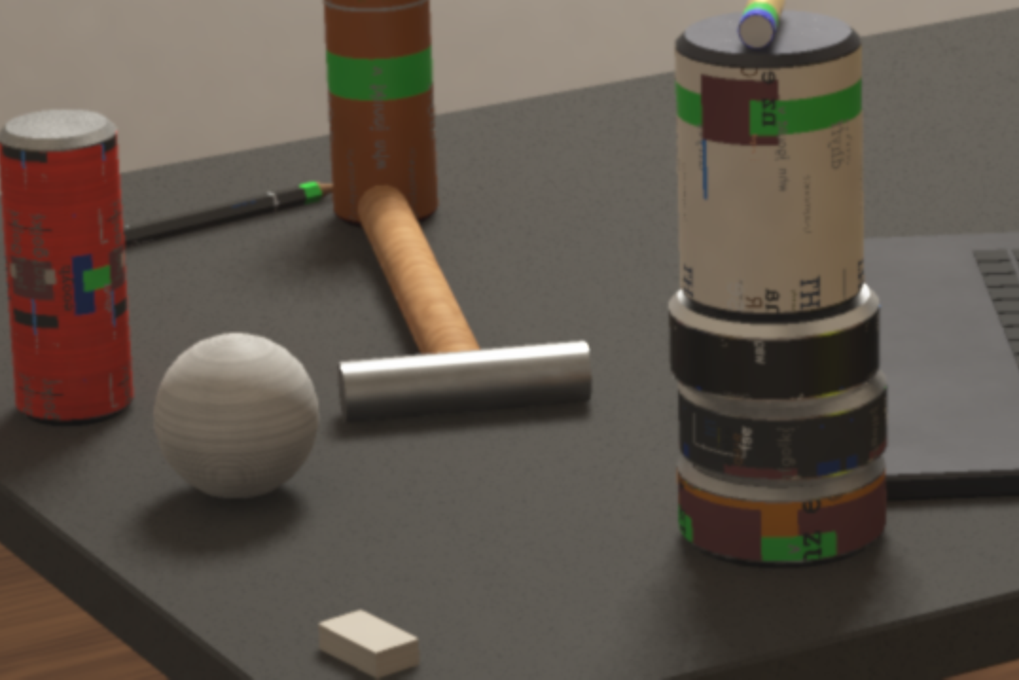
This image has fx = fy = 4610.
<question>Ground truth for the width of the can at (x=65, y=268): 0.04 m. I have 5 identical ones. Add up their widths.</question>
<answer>Going by the figure you gave, it's 0.2 m.</answer>
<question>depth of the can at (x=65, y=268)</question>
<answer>Depth: 1.54 m.</answer>
